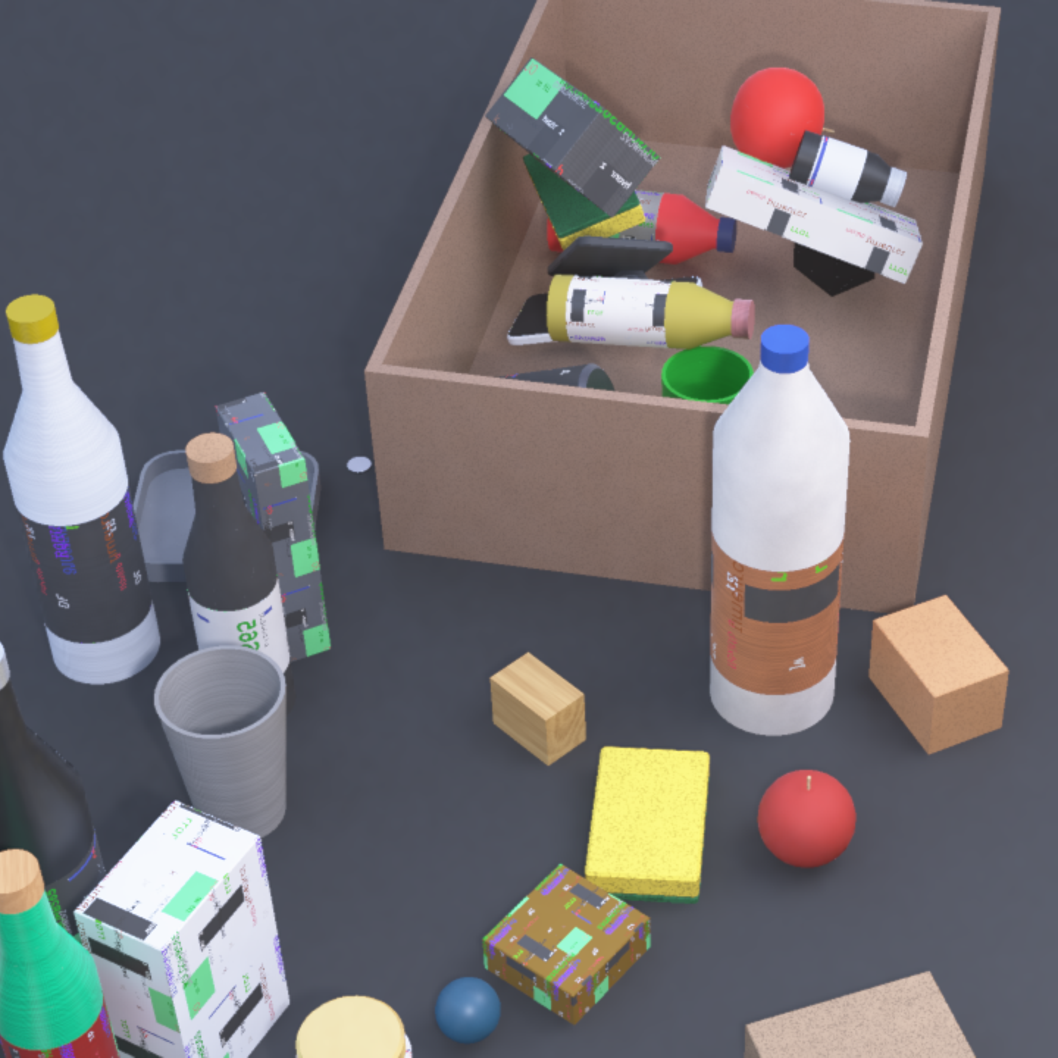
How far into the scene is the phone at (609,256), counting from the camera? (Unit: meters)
Its depth is about 1.88 m.
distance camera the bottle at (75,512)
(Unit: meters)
1.56 m.
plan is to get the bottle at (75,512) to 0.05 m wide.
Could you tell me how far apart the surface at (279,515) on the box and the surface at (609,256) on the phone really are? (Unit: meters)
That's roughly 0.41 m.
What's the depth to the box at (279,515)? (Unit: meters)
Close to 1.6 m.
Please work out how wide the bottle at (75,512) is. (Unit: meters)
Something like 0.07 m.
